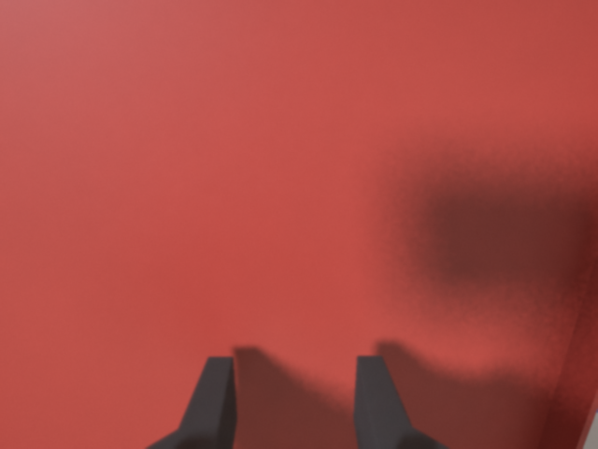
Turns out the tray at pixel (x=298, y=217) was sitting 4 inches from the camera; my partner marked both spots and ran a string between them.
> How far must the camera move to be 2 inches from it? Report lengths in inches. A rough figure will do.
2 inches
